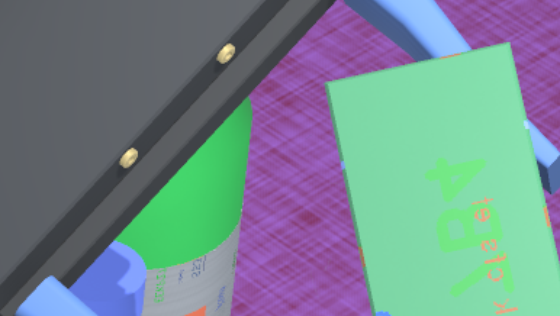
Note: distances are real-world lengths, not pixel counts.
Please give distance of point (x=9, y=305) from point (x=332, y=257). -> 1820 mm
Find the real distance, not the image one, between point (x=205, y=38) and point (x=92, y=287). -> 258 mm
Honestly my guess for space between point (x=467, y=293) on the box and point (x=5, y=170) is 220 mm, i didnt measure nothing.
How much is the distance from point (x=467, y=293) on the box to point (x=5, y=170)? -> 144 mm
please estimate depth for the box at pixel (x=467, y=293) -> 820 mm
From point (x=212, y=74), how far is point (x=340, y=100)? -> 96 mm
